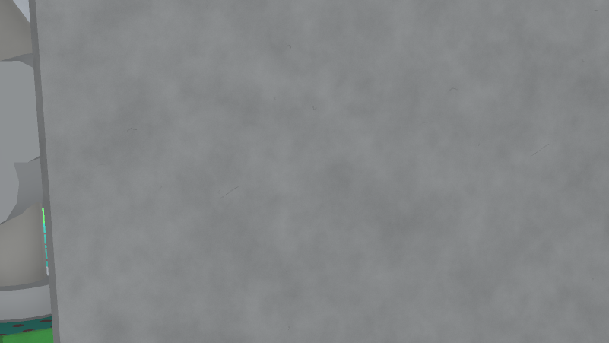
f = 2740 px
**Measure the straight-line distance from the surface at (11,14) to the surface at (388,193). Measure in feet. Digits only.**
1.4

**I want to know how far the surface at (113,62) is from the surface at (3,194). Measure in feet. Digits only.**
1

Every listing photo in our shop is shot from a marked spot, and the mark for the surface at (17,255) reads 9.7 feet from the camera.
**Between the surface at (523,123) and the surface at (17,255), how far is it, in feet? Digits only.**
1.8

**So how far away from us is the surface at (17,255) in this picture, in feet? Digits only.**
9.7

